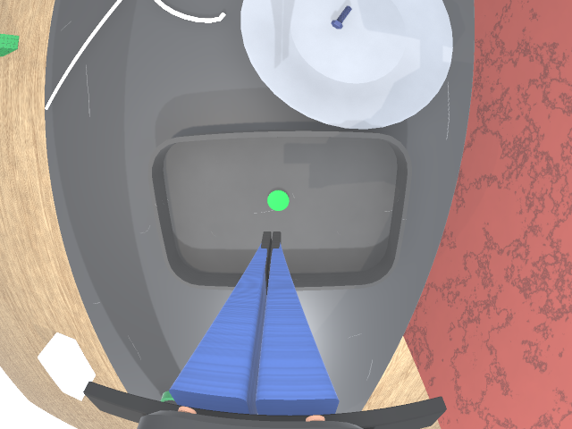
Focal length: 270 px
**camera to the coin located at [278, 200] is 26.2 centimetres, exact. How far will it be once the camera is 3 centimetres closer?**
23.2 centimetres.

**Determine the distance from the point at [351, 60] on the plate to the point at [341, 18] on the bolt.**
4.1 centimetres.

